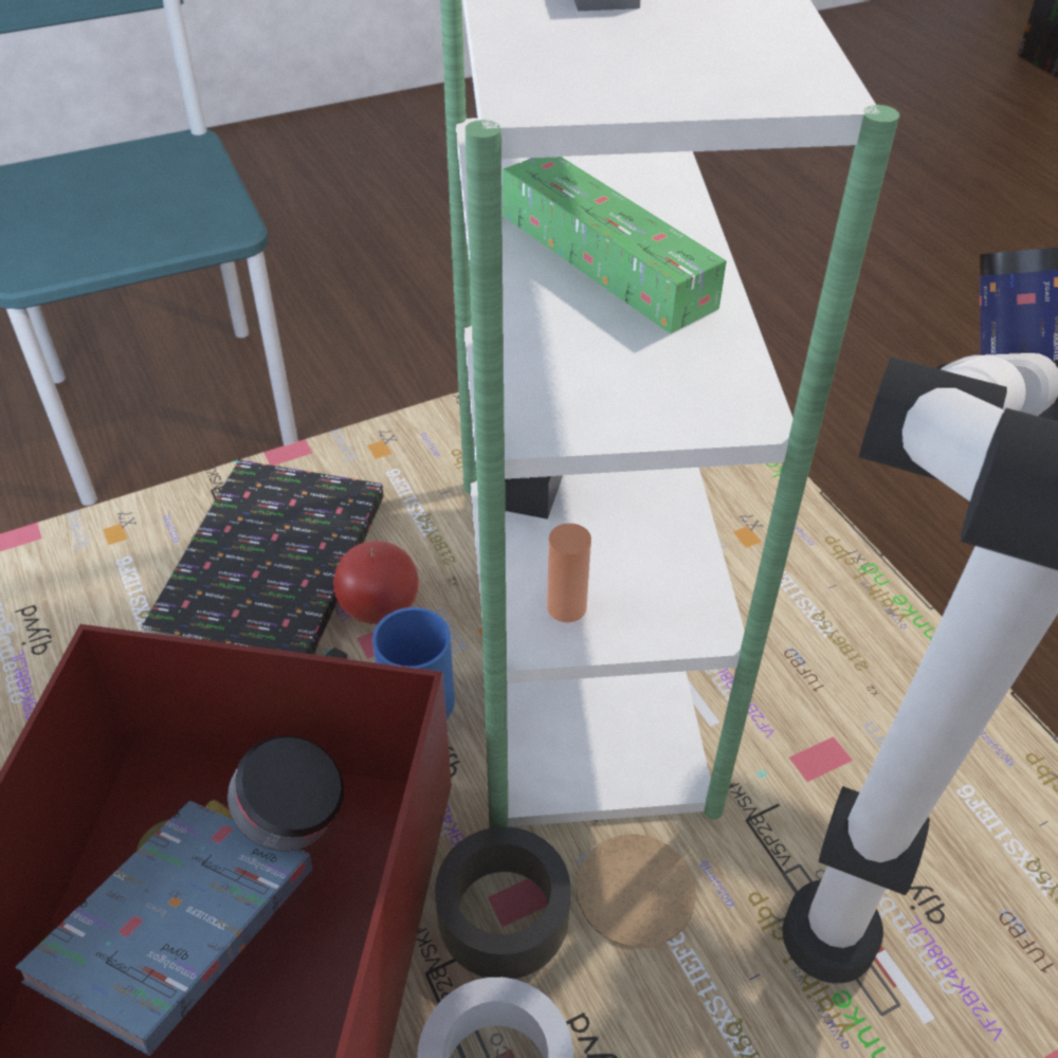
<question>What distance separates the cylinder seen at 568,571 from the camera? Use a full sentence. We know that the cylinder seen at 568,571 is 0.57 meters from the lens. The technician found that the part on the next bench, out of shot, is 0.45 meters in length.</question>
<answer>The z-distance from the camera to the cylinder seen at 568,571 is 0.57 meters.</answer>
